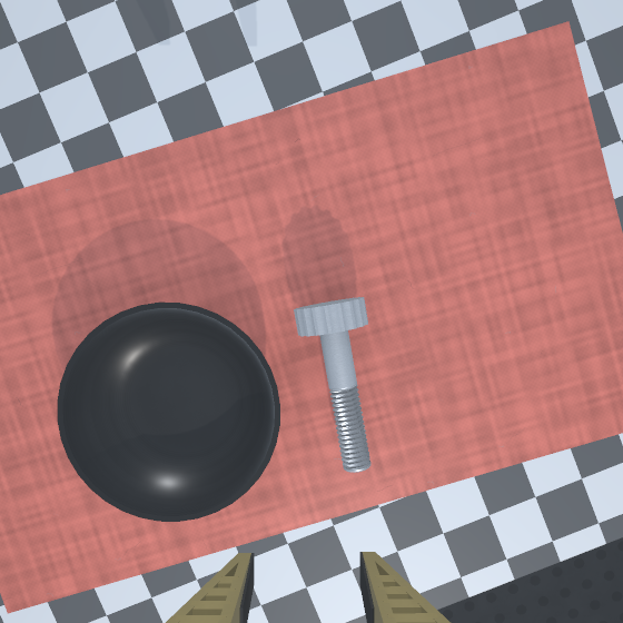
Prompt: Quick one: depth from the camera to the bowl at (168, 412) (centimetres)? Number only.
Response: 25.9

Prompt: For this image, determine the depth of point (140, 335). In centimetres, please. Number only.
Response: 24.8

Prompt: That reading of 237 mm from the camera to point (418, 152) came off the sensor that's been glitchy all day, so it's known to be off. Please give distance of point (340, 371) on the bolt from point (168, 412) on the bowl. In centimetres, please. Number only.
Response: 10.5

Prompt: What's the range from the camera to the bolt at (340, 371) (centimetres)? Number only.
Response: 23.5

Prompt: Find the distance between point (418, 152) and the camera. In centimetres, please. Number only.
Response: 25.5

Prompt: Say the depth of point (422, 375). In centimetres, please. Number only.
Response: 26.2

